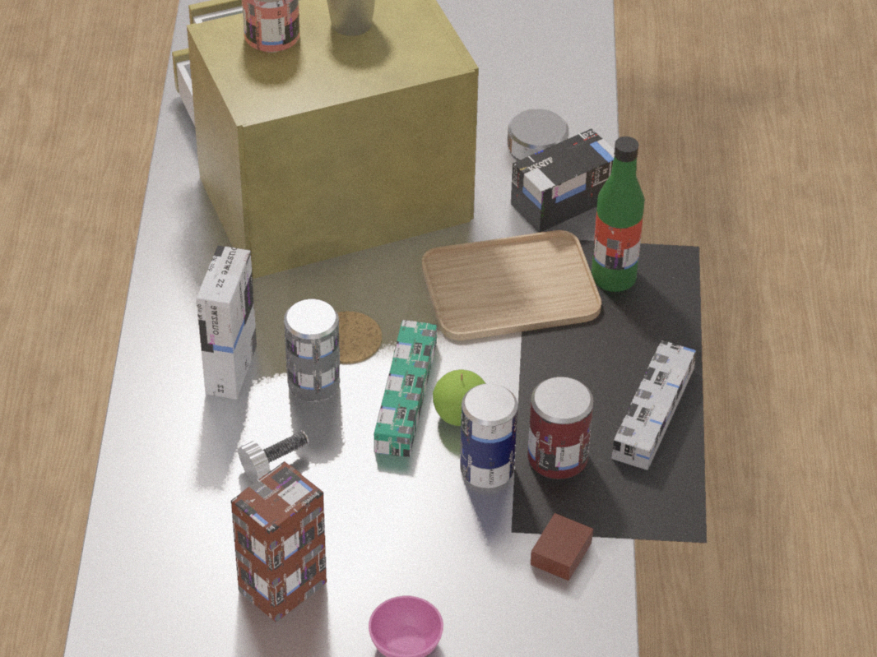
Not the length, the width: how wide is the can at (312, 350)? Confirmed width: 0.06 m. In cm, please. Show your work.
Real span = 6.0 cm (from the question)
So the width is 6.0 cm.
